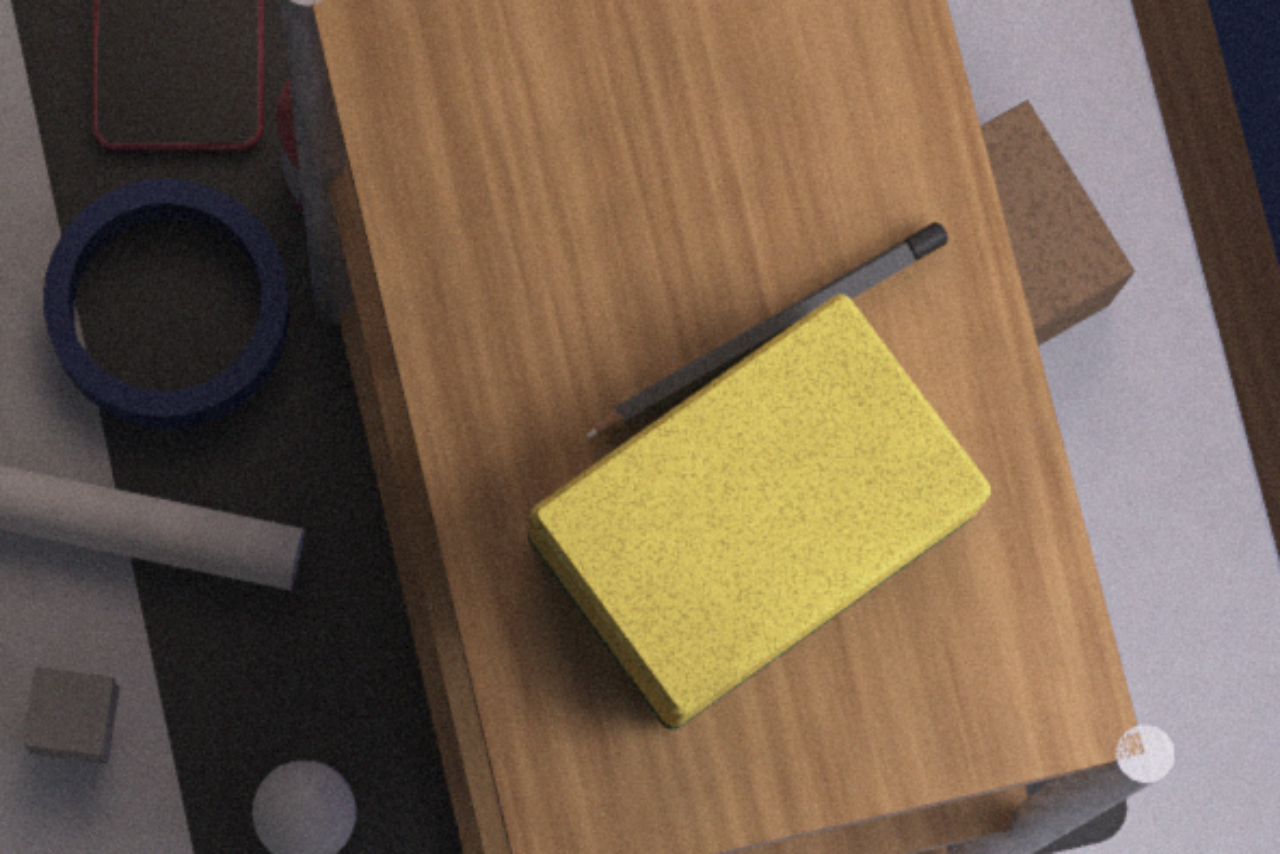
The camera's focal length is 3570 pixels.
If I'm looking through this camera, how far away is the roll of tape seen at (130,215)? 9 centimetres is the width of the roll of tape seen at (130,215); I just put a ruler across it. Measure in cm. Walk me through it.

Real span ≈ 9.0 cm, as given
Opposite edges: (44, 304), (288, 304)
Apparent span = 288 - 44 = 244 px
Depth = focal length × real span / apparent span = 3570 × 9.0 / 244 = 131.7 cm
